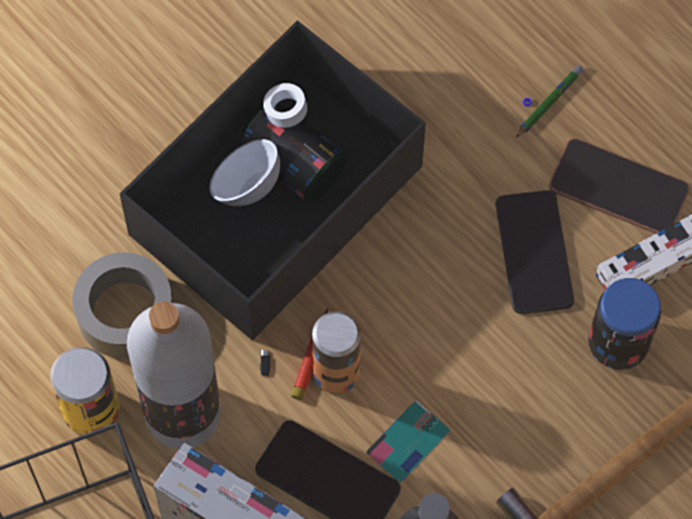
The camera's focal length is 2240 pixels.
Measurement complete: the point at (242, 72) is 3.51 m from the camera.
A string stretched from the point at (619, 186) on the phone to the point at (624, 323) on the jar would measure 0.32 m.
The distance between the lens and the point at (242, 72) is 3.51 m.
